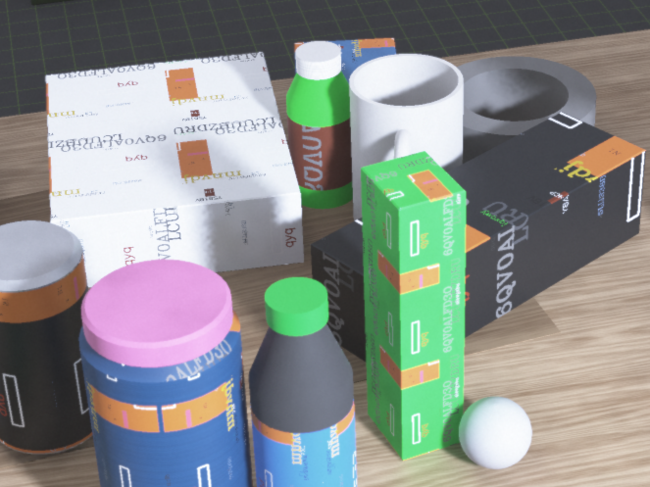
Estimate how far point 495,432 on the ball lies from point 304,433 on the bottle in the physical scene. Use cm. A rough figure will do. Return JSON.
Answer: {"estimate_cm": 14}
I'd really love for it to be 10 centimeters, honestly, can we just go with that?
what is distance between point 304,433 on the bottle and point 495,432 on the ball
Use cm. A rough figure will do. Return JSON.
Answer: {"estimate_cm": 14}
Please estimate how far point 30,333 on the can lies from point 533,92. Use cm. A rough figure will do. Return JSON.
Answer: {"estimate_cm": 47}
